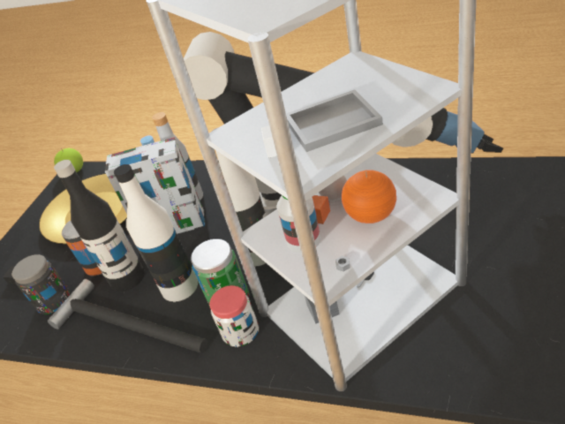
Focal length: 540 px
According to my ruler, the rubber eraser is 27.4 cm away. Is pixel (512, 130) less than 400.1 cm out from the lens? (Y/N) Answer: Y
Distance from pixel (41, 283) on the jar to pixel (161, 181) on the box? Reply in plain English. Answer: As the crow flies, pixel (161, 181) on the box to pixel (41, 283) on the jar is 30.8 cm.
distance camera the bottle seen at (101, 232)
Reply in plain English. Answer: In camera coordinates, the bottle seen at (101, 232) has a depth of 101.9 cm.
